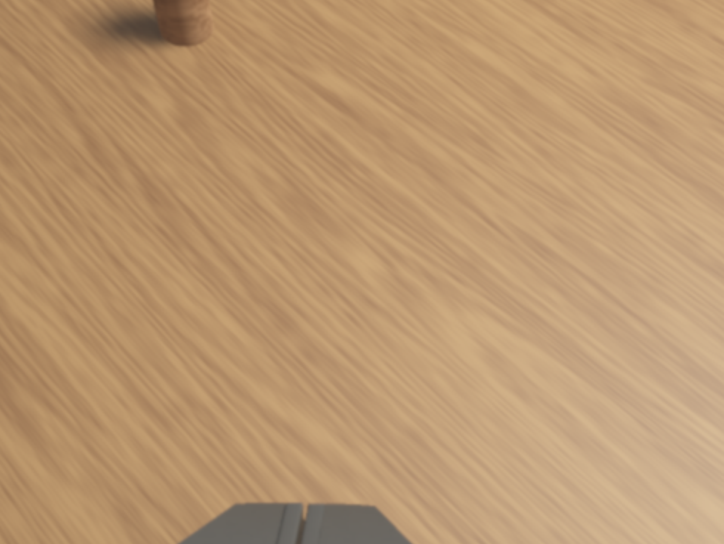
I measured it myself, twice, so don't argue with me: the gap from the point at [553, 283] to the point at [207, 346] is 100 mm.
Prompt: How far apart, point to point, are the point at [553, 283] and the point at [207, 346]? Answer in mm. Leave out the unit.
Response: 100

